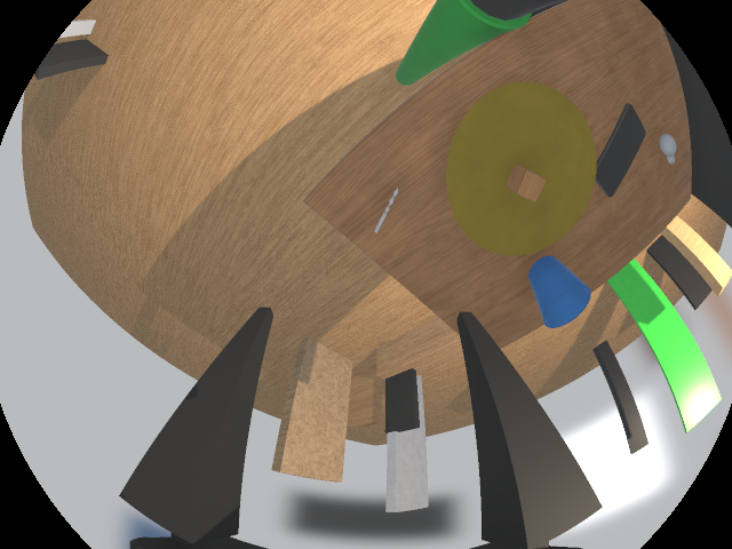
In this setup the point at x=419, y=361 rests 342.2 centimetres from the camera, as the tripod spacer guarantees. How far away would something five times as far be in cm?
1711
